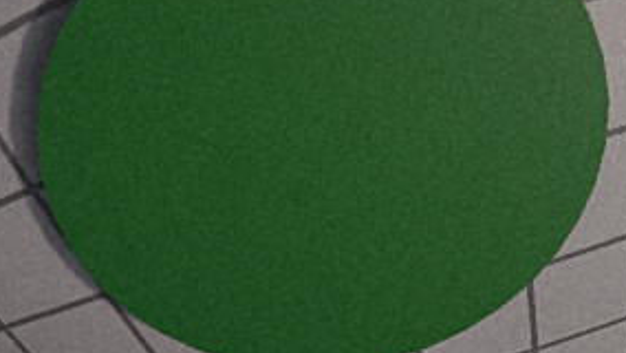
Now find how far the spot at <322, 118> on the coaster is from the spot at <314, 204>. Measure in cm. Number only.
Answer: 1.5
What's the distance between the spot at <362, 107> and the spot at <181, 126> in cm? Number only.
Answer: 2.5
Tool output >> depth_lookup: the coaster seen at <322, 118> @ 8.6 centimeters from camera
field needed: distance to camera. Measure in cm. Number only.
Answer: 8.6
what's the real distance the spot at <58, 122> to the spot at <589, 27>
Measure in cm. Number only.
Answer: 7.6
